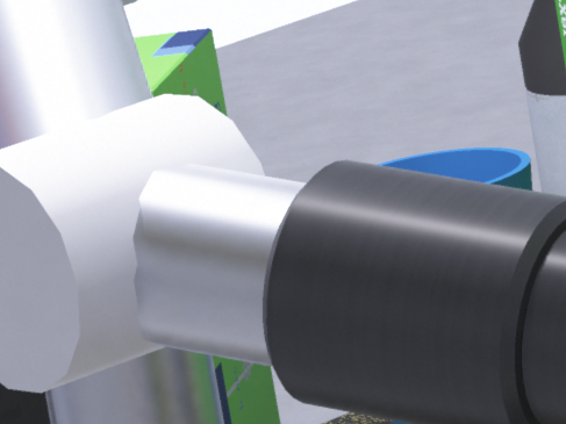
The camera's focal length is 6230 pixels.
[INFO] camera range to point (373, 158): 6.8 metres
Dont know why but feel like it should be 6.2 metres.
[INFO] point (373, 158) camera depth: 6.8 metres
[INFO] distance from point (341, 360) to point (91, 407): 0.2 metres
